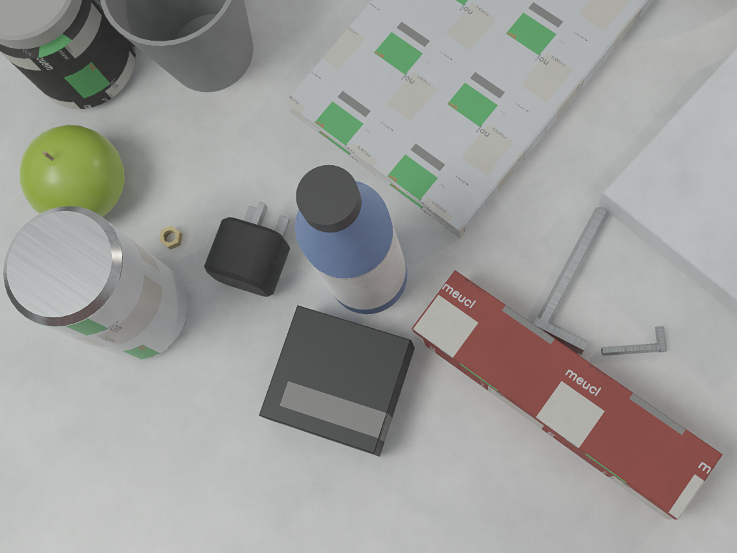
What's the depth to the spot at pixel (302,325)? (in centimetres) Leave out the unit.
56.6
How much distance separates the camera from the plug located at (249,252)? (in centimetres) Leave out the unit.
57.2
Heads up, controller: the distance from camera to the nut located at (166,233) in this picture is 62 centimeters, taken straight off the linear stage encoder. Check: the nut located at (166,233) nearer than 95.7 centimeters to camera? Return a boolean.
true
